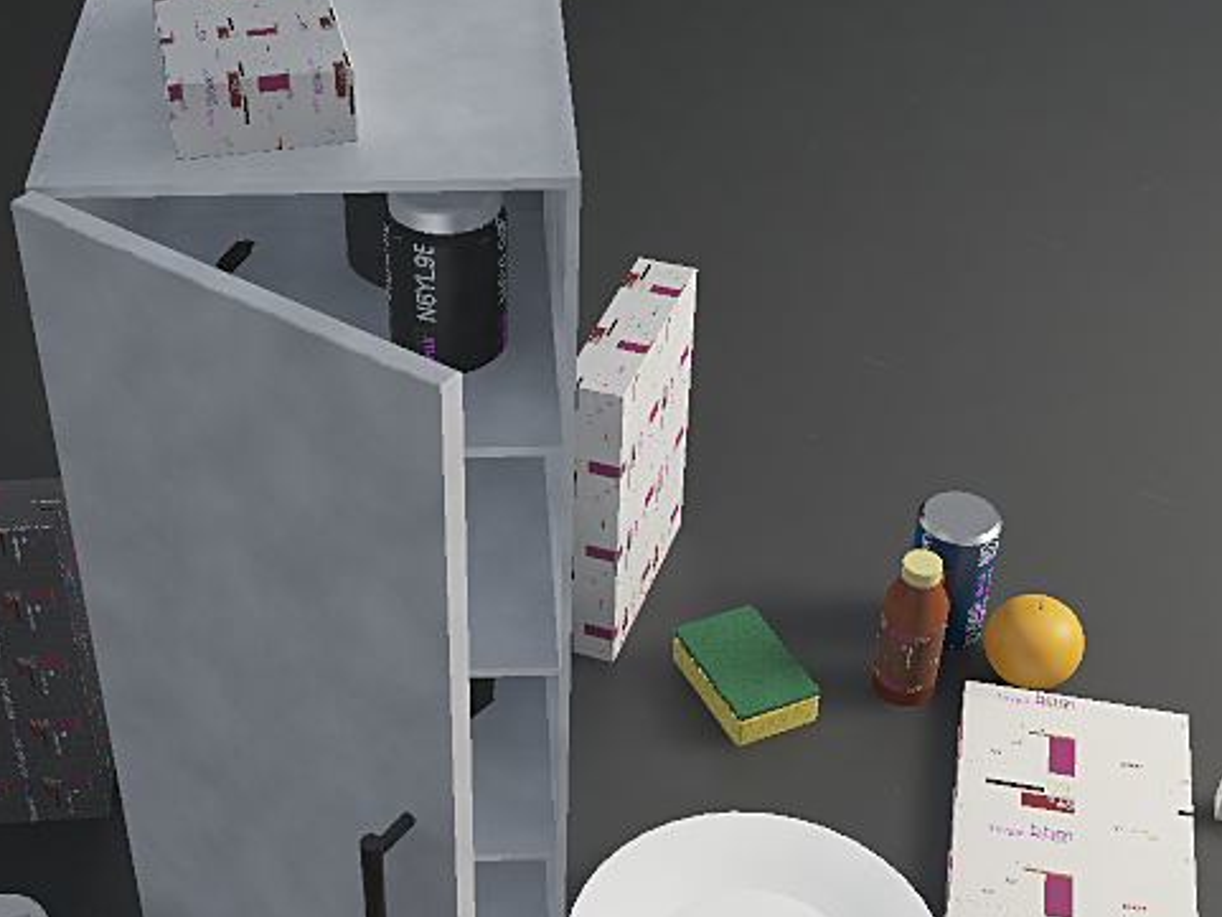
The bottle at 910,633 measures 0.05 m across.
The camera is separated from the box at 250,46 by 0.95 m.
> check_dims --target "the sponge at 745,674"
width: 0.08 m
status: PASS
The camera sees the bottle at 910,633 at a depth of 1.54 m.
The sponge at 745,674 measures 0.08 m across.
